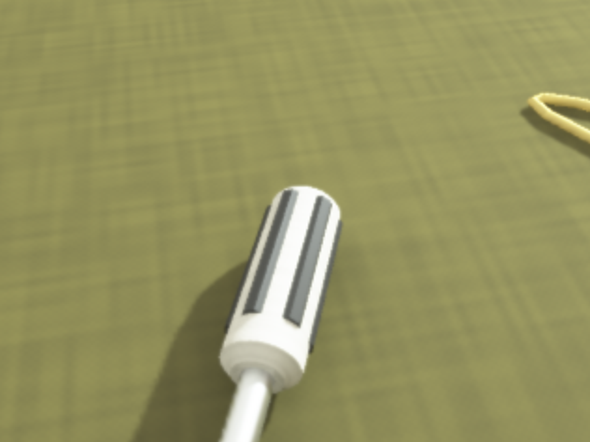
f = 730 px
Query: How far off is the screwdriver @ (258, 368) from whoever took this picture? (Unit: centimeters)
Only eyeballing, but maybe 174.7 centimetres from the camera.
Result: 14.5
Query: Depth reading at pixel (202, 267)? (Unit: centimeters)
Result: 18.4
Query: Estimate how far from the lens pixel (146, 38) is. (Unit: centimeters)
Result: 26.7
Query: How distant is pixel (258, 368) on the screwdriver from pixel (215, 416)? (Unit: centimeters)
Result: 1.7
